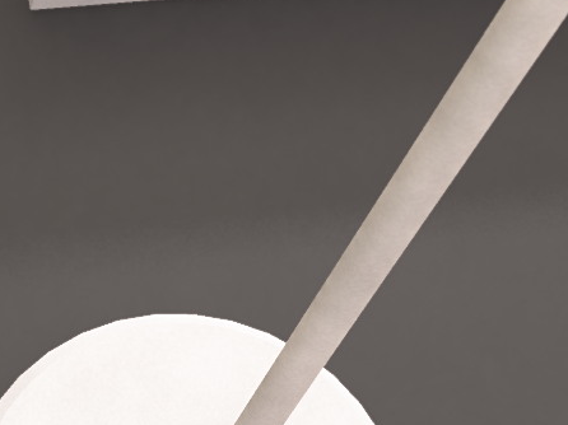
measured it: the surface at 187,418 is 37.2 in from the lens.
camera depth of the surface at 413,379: 38.8 in.
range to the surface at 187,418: 37.2 in.
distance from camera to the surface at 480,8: 40.9 in.
